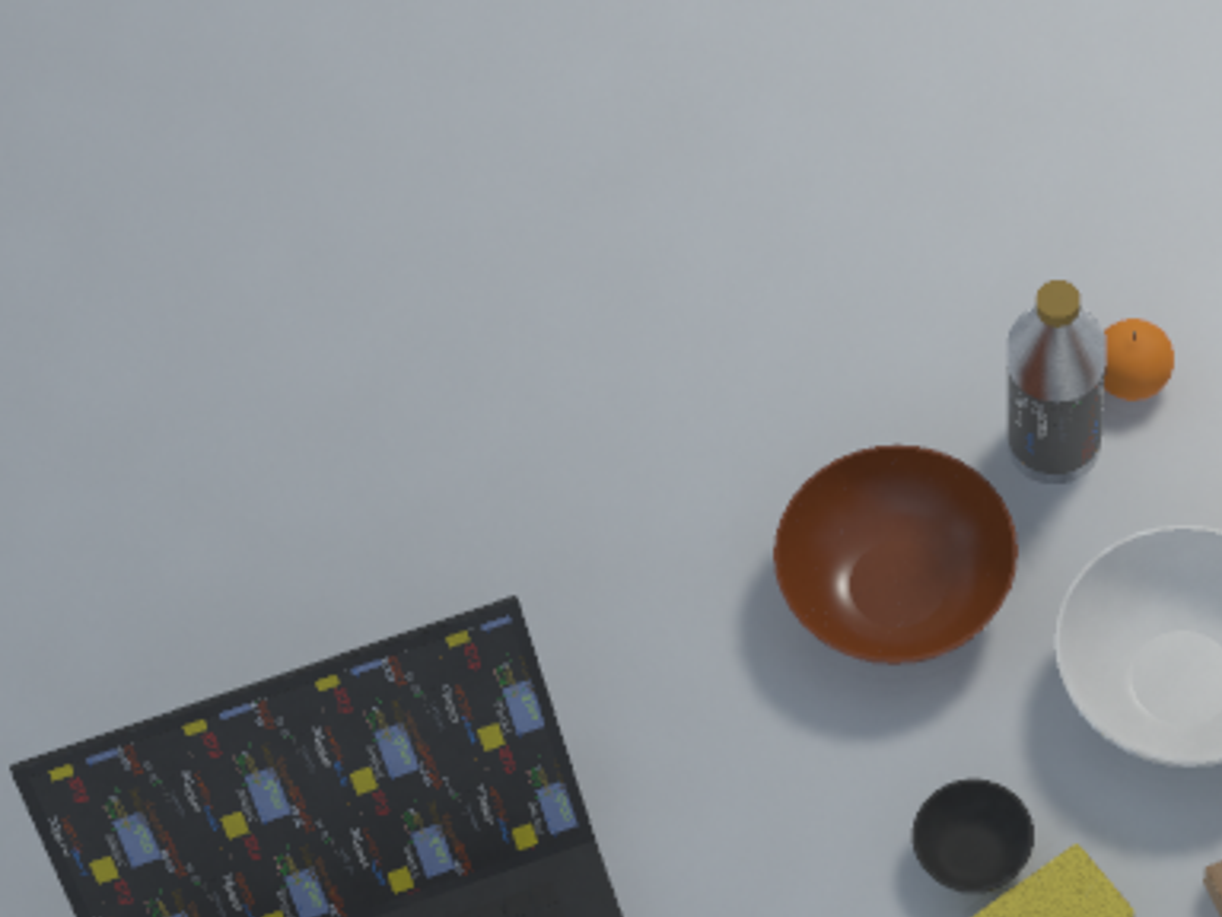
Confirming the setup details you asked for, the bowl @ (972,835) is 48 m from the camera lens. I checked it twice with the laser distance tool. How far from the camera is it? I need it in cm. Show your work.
48 m can't be right, so I'll go by the picture.
Actual size ≈ 8.0 cm
Opposite edges: (914, 837), (1032, 837)
Size in pixels = 1032 - 914 = 118 px
Focal length ≈ 3290 px
Distance from the camera = focal length × actual size / size in pixels = 3290 × 8.0 / 118 = 223.1 cm
